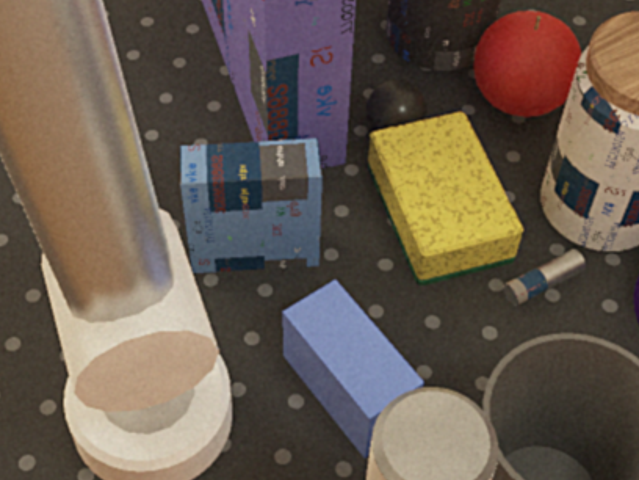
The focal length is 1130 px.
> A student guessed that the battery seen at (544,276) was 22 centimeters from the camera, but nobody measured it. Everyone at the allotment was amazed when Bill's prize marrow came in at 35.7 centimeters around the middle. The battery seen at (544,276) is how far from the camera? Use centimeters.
Around 66.7 centimeters.
